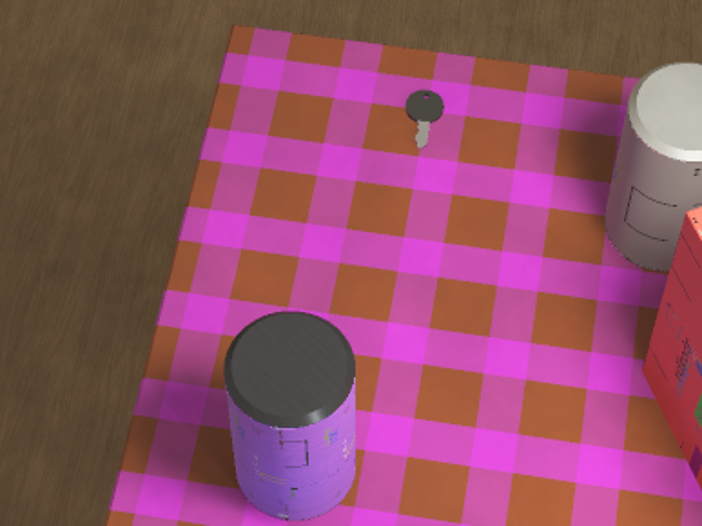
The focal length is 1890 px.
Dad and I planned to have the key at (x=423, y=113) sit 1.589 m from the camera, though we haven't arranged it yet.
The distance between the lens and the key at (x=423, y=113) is 1.165 m.
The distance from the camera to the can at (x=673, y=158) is 1.008 m.
